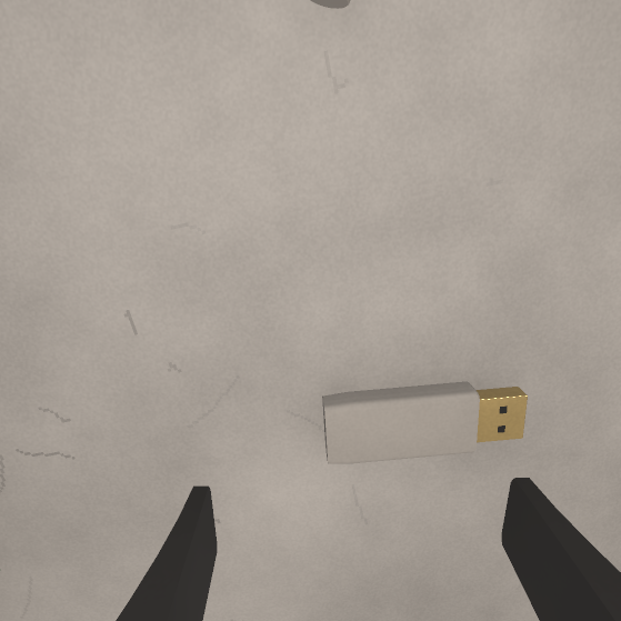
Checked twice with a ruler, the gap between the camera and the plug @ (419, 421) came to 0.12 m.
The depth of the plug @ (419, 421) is 0.12 m.
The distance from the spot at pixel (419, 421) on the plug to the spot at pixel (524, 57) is 0.096 m.
